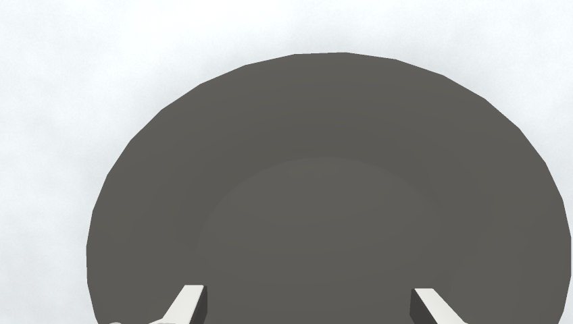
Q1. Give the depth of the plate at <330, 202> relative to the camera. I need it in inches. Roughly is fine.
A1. Around 9 in.

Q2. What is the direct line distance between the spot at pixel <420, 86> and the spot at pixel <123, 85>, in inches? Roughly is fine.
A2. Around 6 in.

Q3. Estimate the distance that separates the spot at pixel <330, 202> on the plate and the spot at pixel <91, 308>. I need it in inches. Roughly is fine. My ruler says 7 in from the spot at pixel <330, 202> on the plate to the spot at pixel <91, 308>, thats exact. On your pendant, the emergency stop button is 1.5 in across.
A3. 7 in.

